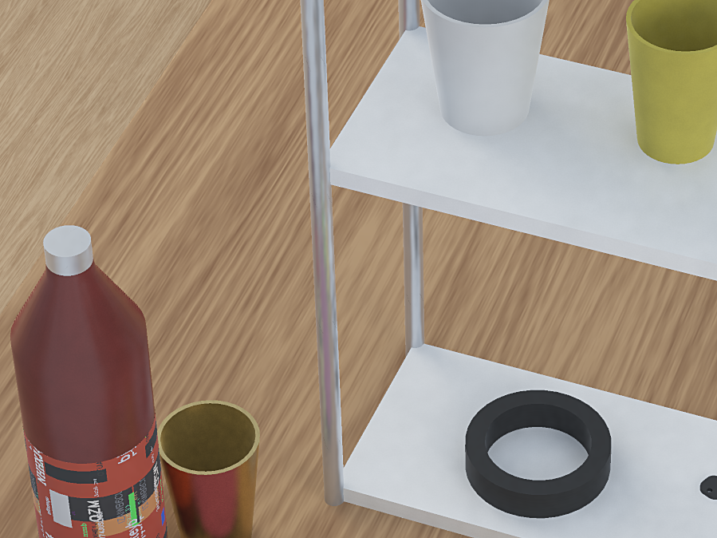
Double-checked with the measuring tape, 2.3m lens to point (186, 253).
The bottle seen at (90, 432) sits 1.9m from the camera.
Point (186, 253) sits 2.3m from the camera.
